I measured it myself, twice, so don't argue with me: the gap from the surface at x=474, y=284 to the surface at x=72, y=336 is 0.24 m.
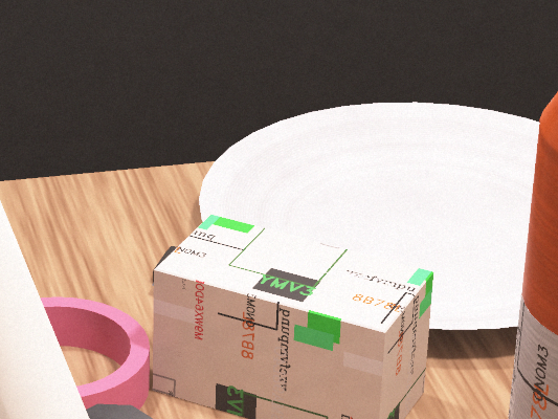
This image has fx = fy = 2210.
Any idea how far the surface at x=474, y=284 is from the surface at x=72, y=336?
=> 0.24 m
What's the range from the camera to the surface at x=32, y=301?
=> 0.709 m
